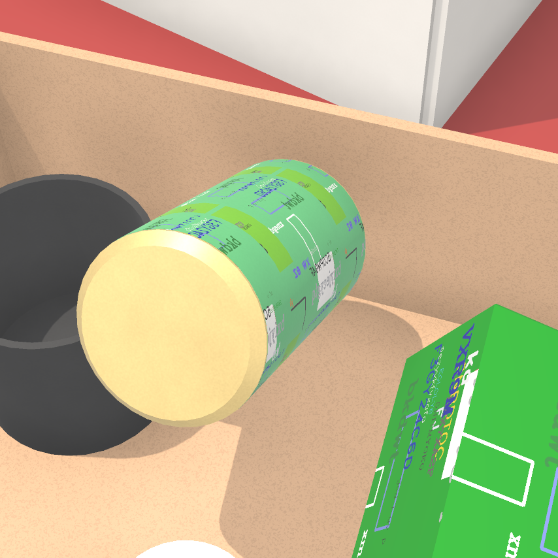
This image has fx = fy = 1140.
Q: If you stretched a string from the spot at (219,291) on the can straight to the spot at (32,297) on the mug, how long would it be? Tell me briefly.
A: About 20.6 centimeters, straight-line.
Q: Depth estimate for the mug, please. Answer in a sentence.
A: I'd say 52.8 centimeters.
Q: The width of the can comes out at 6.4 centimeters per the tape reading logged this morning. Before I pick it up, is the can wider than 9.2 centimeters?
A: No.
